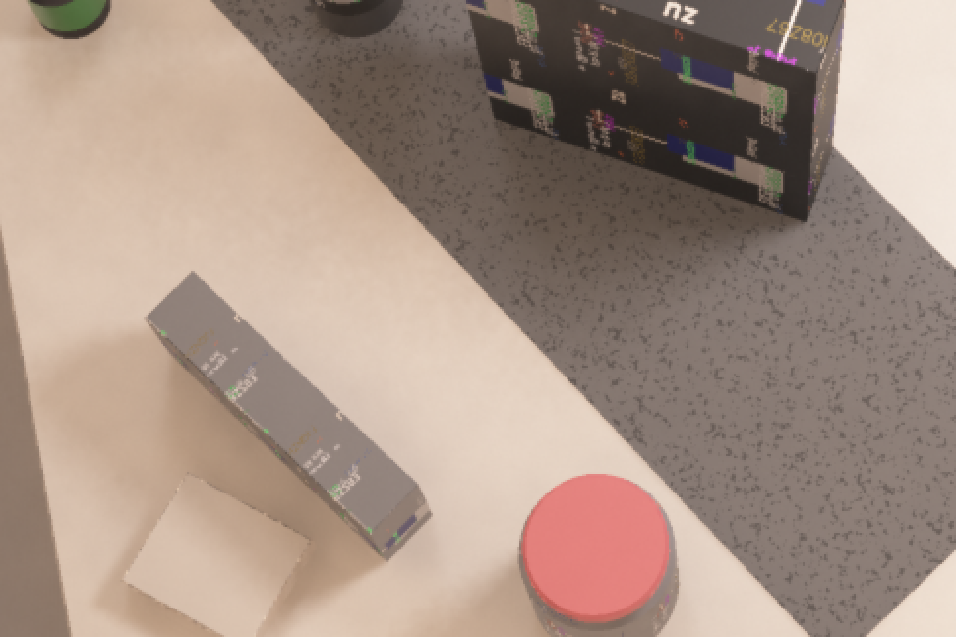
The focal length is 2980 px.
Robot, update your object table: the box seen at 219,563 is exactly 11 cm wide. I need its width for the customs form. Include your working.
Actual size ≈ 11.0 cm (as stated)
There's nothing to calculate: the width is 11.0 cm.
